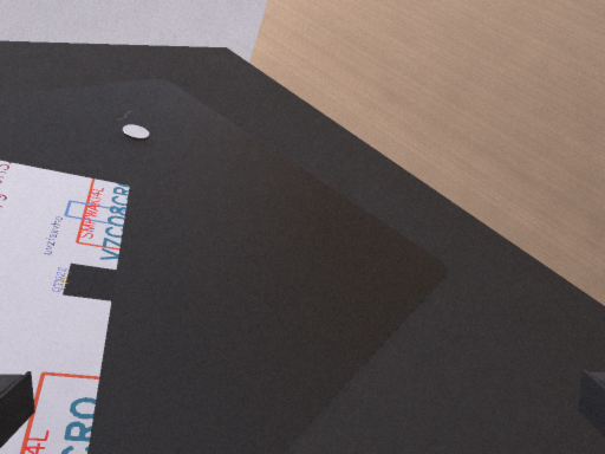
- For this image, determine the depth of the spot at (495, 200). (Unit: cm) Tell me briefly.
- Estimated at 53.5cm.
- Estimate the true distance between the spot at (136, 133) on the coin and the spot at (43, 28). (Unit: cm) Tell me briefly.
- Somewhere around 242.9cm.
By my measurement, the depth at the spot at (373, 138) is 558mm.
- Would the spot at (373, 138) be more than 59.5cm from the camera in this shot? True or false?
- False
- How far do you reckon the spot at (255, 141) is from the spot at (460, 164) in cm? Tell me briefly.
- 19.9cm
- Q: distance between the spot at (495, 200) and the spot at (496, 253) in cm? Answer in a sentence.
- It comes to 9.5cm.
